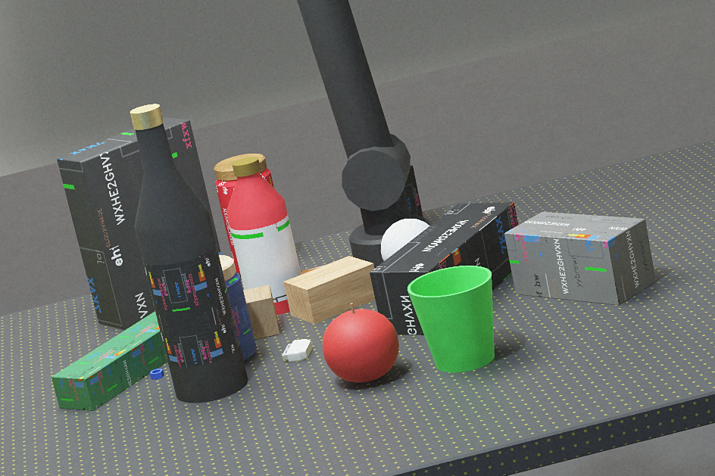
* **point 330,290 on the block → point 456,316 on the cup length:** 1 foot
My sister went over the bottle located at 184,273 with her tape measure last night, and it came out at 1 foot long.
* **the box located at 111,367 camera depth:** 7 feet
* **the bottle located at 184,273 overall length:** 1 foot
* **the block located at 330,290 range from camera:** 7 feet
